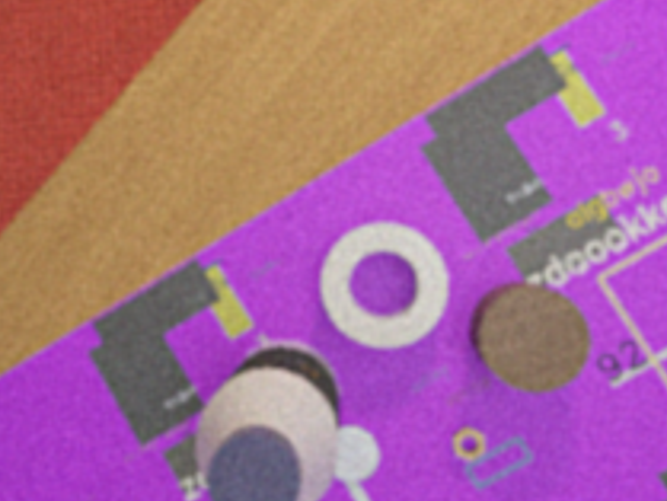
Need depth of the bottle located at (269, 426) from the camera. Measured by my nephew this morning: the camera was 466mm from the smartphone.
264mm

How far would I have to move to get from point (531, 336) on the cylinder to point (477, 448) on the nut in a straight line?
62mm

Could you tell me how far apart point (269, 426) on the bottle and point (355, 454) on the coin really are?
120mm

